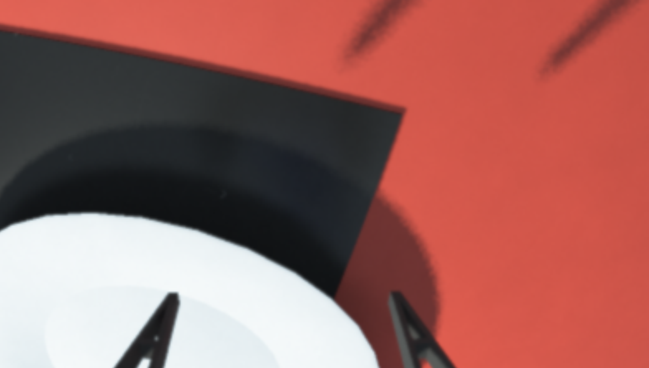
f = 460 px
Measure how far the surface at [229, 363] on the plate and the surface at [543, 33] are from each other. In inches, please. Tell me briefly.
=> Roughly 9 inches.
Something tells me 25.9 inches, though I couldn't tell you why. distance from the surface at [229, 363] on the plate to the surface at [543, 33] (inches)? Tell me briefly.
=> It's about 9 inches.
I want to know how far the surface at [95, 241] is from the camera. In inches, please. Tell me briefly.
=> Estimated at 7.2 inches.
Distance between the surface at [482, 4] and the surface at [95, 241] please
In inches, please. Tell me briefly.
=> It comes to 7.4 inches.
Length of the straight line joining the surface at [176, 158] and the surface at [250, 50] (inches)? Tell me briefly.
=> That's roughly 2.2 inches.
